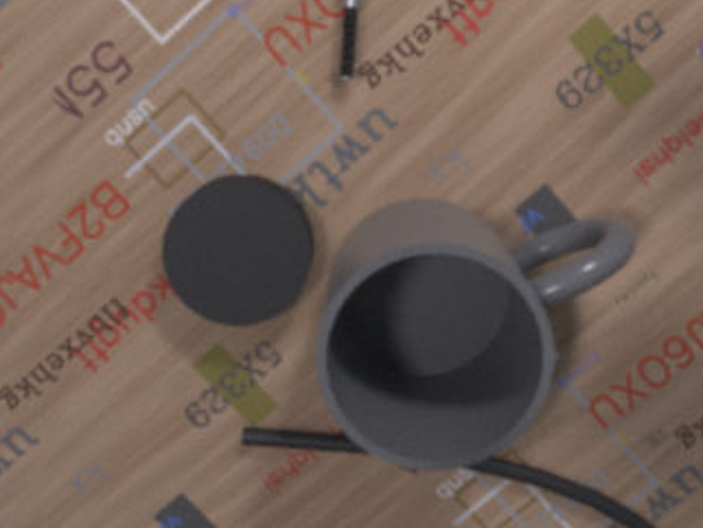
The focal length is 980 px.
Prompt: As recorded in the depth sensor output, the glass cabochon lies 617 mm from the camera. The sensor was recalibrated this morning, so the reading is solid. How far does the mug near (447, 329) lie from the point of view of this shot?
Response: It's about 352 mm away.

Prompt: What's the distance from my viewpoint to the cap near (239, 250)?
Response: Approximately 333 mm.

